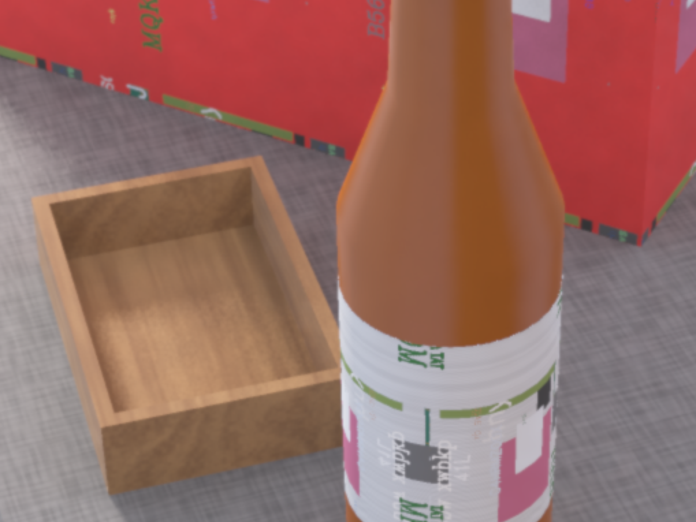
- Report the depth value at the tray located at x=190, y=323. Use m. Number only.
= 0.792
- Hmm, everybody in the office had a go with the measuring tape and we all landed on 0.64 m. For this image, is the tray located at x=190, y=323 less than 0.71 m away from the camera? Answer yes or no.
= yes
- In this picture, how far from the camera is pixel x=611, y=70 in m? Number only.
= 0.635
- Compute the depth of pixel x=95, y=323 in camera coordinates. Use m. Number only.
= 0.641
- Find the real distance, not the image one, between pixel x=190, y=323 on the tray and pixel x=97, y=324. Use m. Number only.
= 0.026
